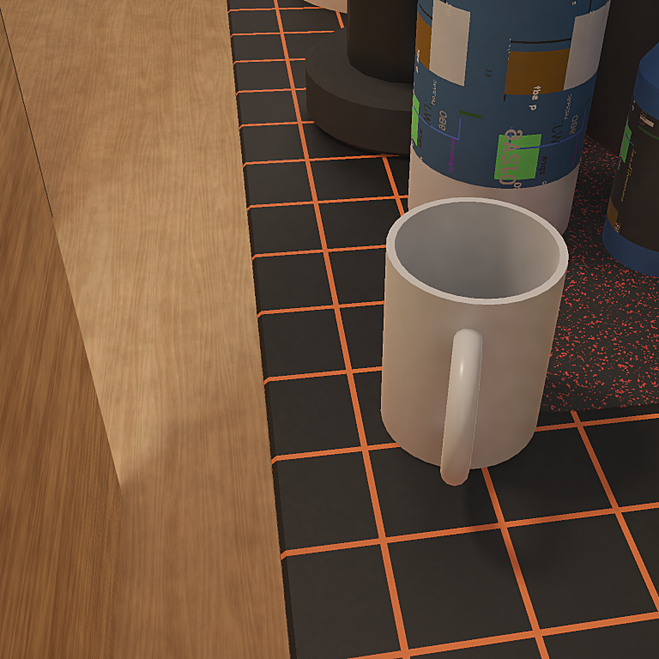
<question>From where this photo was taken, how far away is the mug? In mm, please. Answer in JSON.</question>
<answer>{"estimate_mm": 311}</answer>
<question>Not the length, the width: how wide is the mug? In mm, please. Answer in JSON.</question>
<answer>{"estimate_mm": 62}</answer>
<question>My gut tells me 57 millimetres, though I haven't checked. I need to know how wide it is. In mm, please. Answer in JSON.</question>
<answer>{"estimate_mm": 62}</answer>
